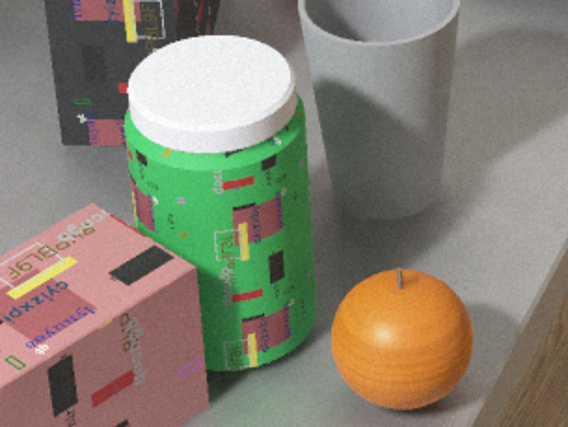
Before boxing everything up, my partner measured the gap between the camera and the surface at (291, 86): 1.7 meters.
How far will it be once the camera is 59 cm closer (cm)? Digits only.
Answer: 111
